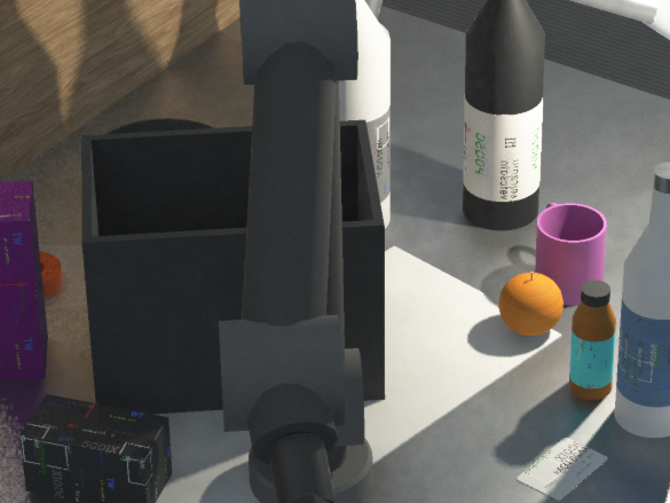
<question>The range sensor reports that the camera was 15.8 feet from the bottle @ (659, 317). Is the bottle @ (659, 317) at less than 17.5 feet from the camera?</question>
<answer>yep</answer>
